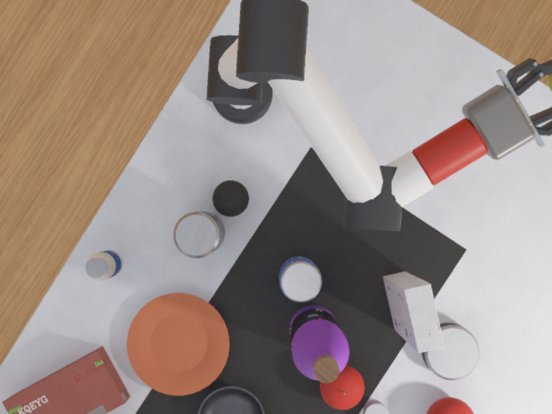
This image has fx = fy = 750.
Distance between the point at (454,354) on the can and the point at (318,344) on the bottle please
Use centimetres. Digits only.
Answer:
29.9
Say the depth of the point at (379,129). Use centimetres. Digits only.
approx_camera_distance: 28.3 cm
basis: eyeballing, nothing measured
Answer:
117.8
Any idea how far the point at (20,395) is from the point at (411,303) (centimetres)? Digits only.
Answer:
61
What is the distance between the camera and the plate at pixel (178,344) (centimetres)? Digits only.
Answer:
117.2
